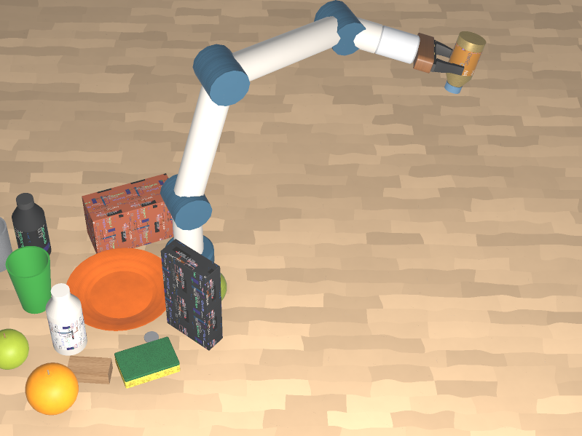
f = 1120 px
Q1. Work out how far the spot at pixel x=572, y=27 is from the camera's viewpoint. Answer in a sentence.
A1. The camera is 8.5 ft from the spot at pixel x=572, y=27.

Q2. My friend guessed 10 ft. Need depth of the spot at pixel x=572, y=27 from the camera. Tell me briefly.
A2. Close to 8.5 ft.

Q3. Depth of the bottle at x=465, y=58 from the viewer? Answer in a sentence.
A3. It's about 6.4 ft away.

